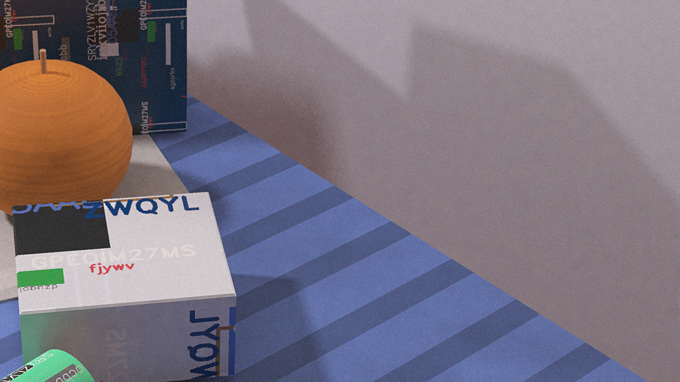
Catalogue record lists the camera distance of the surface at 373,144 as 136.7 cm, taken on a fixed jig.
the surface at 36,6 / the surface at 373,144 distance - 59.9 cm
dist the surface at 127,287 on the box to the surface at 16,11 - 20.9 cm
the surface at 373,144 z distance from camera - 136.7 cm
